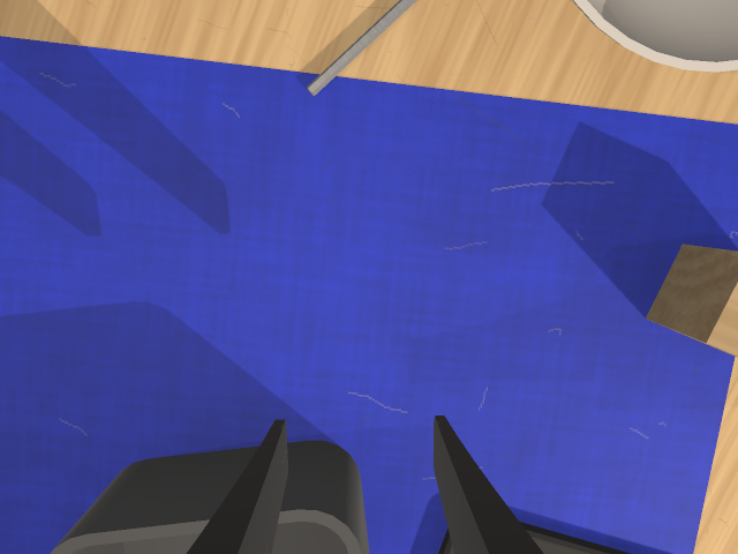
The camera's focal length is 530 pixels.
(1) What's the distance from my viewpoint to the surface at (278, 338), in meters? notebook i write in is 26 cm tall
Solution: 0.201
